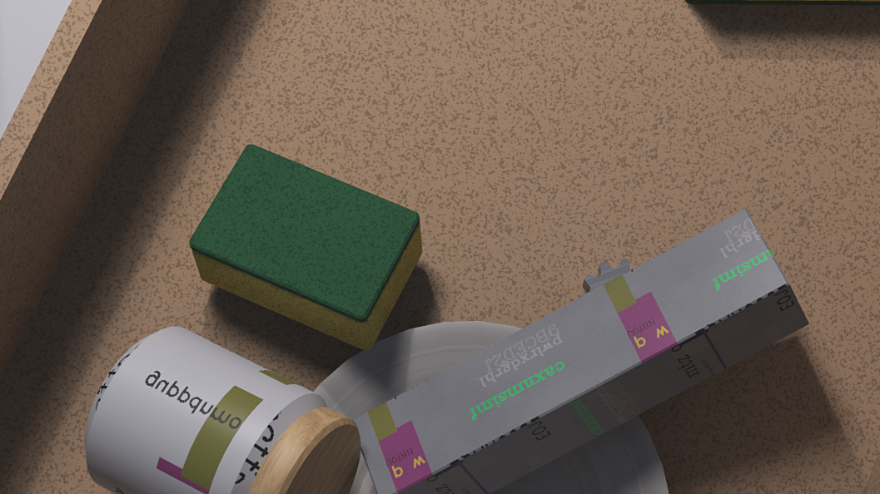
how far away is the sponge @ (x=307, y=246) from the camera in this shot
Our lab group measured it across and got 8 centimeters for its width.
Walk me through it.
Real size = 8.0 cm, as given
Opposite edges: (277, 312), (335, 179)
Apparent size = √((335 − 277)² + (312 − 179)²) = 145 px
Focal length ≈ 1910 px
Depth = focal length × real size / apparent size = 1910 × 8.0 / 145 = 105.4 cm
